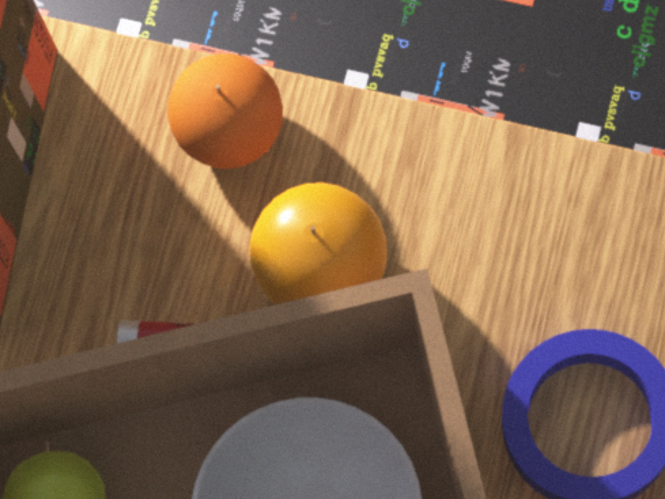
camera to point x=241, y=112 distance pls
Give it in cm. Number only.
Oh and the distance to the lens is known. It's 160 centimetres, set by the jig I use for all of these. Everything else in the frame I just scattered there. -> 160
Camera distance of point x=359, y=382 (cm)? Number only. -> 161
